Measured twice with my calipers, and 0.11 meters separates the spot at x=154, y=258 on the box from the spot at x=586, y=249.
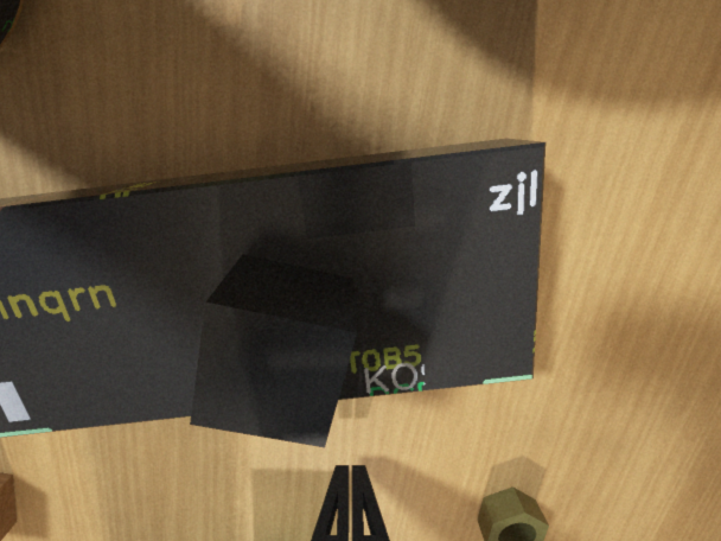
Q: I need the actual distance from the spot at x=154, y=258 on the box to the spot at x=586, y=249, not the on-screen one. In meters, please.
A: 0.11 meters
